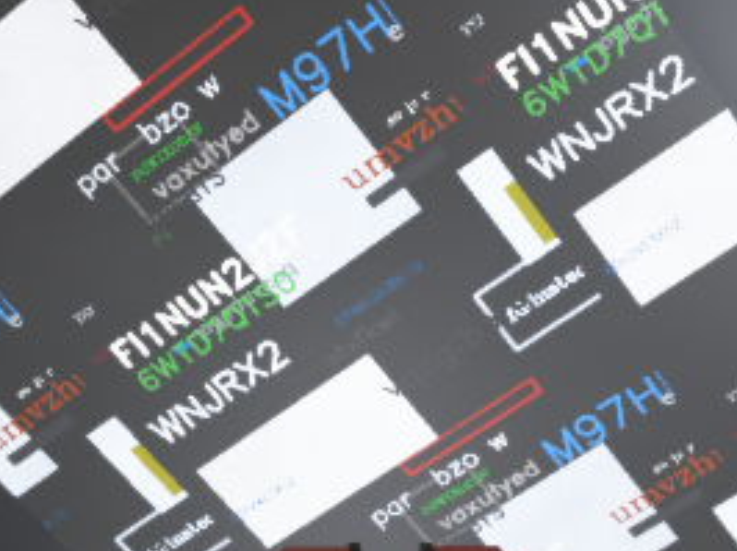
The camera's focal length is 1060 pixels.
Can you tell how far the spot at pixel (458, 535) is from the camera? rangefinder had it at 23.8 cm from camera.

23.8 cm

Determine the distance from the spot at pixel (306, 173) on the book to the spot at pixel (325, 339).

3.6 cm

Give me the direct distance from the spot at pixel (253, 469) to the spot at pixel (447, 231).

6.7 cm

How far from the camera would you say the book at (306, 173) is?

20.5 cm

